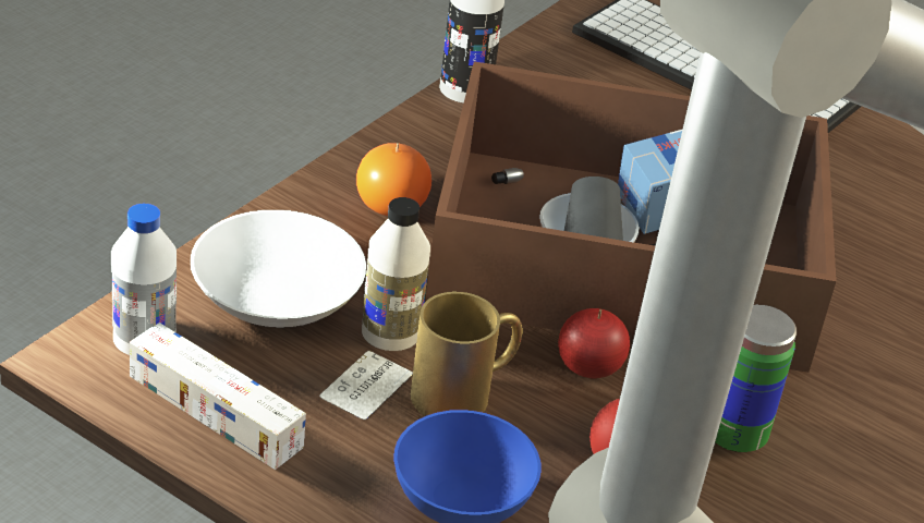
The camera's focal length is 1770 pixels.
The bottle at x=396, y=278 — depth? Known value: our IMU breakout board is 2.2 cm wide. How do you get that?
Physical size ≈ 5.7 cm
Edges: (367, 271), (426, 276)
Size in the image = √((426 - 367)² + (276 - 271)²) = 59 px
Distance = focal length · physical size / size in the image = 1770 · 5.7 / 59 = 171.0 cm
